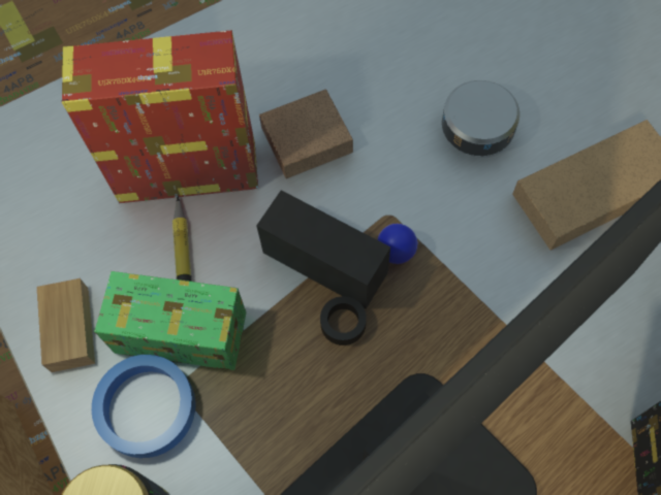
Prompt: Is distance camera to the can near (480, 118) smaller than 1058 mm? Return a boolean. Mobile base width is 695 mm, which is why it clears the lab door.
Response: True.

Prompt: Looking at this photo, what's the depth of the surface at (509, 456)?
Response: 792 mm.

